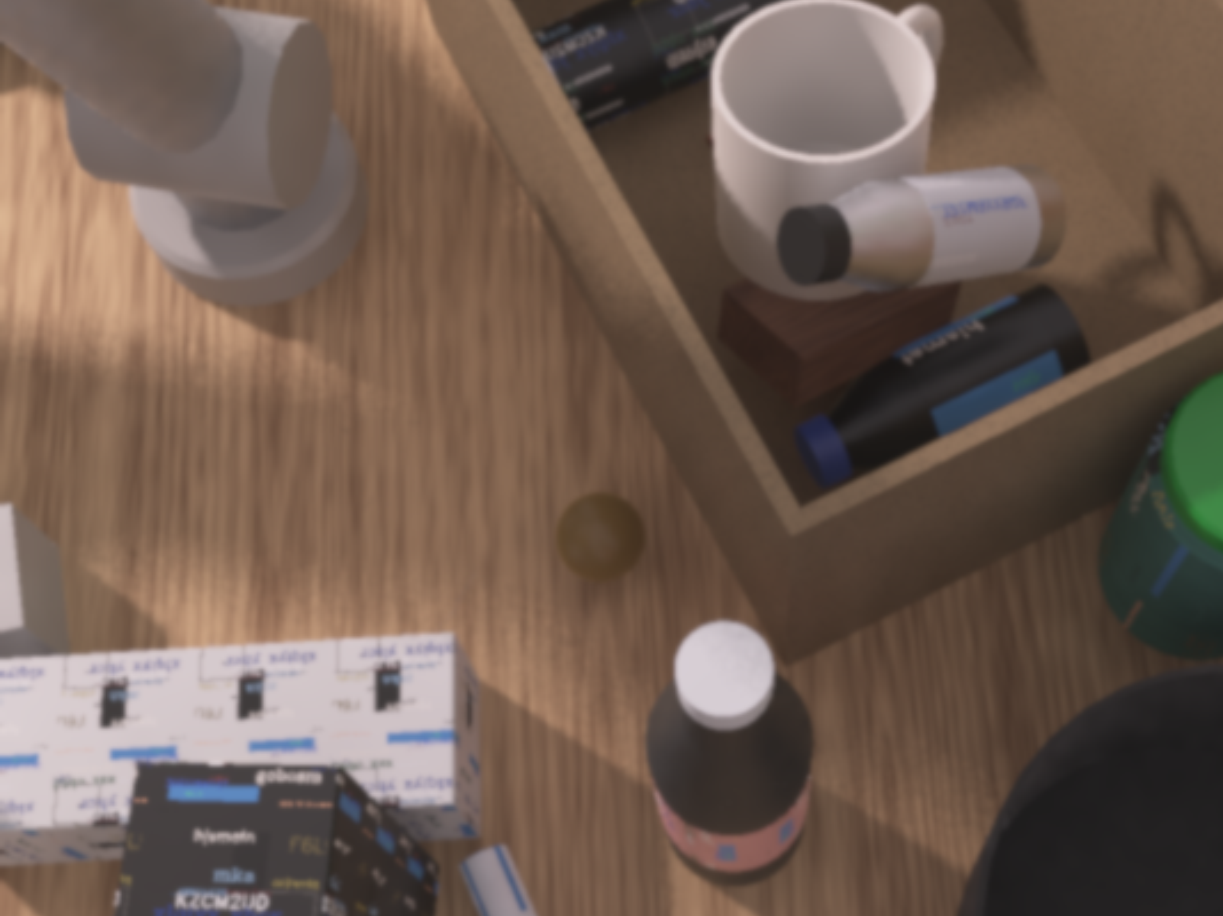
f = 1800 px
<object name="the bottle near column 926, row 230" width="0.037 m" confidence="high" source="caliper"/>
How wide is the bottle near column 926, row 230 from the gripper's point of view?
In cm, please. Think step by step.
Actual size = 3.7 cm (your figure)
No estimate is needed, so the answer is 3.7 cm.
